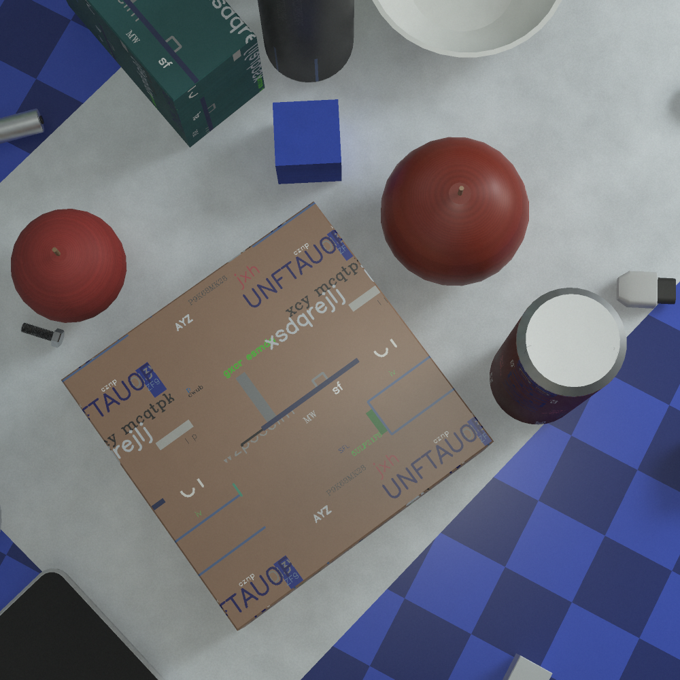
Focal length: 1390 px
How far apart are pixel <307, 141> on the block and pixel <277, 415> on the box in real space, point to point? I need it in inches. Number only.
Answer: 6.2
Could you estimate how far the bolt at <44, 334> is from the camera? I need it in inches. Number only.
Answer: 31.3
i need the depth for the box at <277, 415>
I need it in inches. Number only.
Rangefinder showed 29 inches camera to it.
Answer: 29
